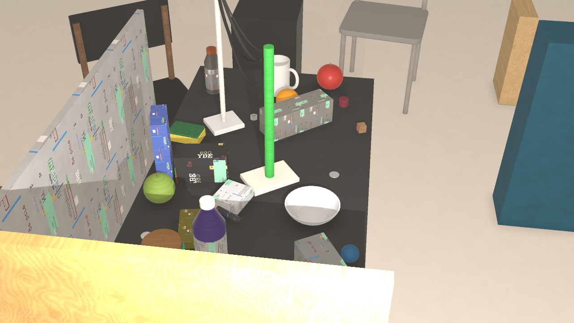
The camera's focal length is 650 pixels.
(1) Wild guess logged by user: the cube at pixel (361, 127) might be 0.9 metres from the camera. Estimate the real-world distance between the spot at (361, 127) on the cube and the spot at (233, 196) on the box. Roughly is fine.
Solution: approximately 0.5 metres
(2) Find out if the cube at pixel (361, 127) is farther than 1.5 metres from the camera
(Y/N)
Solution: Y
